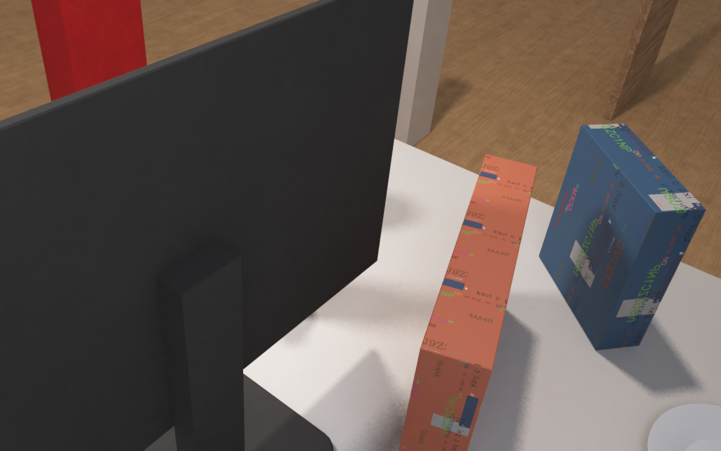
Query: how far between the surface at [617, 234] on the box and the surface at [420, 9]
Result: Around 156.8 cm, point to point.
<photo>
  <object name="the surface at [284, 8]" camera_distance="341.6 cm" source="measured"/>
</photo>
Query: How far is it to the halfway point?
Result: It works out to 170.8 cm.
